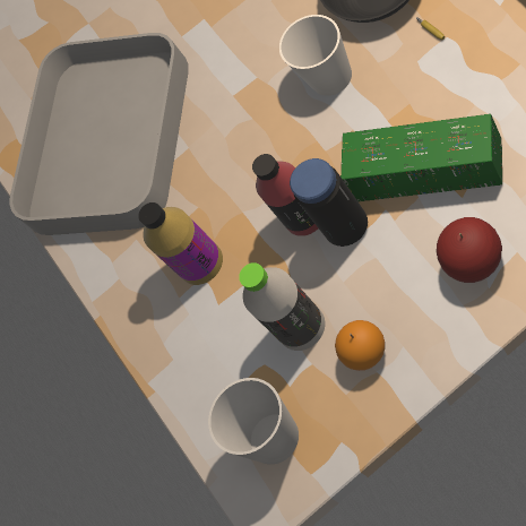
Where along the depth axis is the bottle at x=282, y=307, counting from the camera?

146 cm

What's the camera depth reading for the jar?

151 cm

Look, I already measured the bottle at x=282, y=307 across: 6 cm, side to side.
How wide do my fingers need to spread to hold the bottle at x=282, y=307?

6 cm

